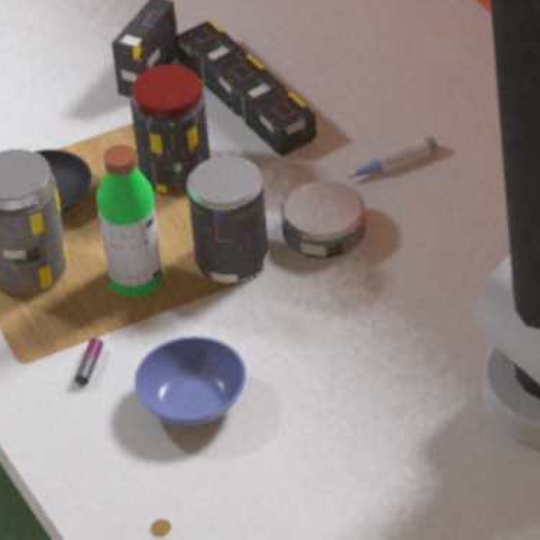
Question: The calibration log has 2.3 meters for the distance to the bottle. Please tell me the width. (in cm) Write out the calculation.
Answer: Depth ≈ 230.0 cm, as given
Opposite edges: (102, 224), (153, 216)
Span in the image = √((153 - 102)² + (224 - 216)²) = 52 px
Focal length ≈ 2480 px
Real span = depth × span in the image / focal length = 230.0 × 52 / 2480 = 4.8 cm
